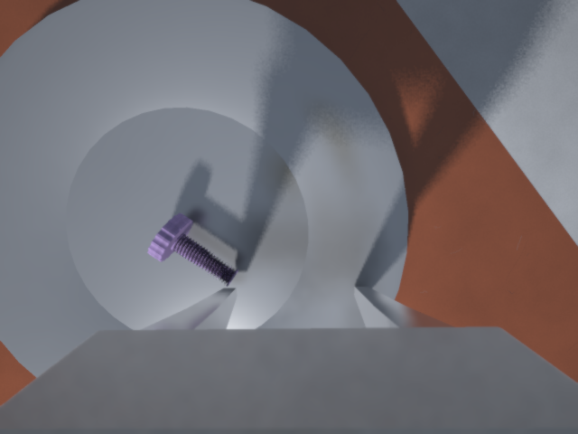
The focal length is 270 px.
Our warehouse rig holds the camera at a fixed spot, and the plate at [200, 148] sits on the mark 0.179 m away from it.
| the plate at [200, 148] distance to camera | 0.179 m |
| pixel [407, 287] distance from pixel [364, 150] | 0.106 m |
